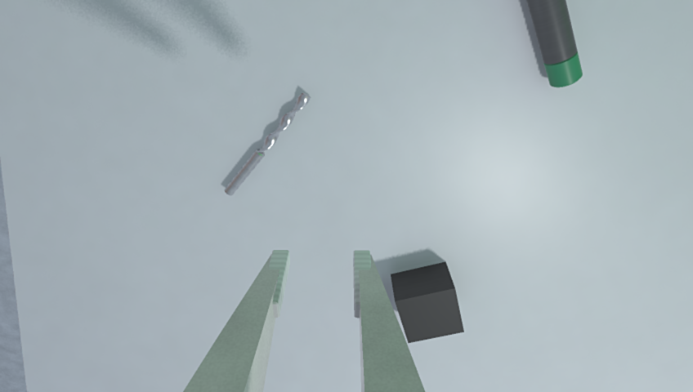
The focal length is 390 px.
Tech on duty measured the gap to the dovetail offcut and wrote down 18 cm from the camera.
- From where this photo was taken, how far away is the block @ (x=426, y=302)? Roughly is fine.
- Roughly 27 cm from the viewpoint.
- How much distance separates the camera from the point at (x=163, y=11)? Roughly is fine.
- I'd estimate 20 cm.
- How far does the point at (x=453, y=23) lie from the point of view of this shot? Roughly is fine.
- I'd estimate 21 cm.
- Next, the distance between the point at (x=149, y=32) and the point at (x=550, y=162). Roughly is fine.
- 25 cm or so.
